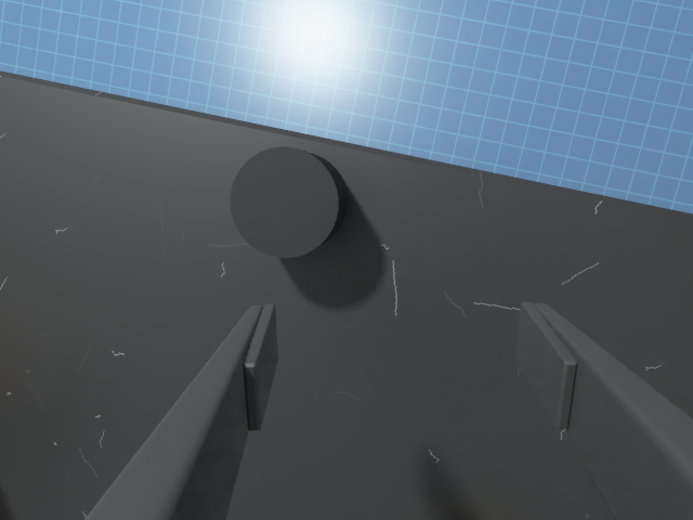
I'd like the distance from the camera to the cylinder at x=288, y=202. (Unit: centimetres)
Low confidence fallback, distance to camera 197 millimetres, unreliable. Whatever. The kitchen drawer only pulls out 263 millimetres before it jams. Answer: Somewhere near 16.7 centimetres.
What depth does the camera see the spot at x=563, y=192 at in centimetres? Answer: Approximately 18.2 centimetres.
